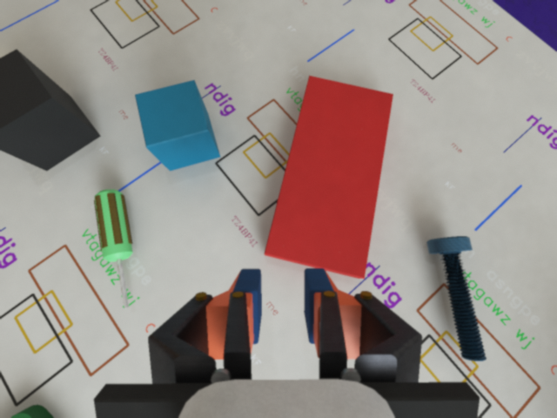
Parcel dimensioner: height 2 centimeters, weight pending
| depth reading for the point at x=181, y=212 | 23 centimeters |
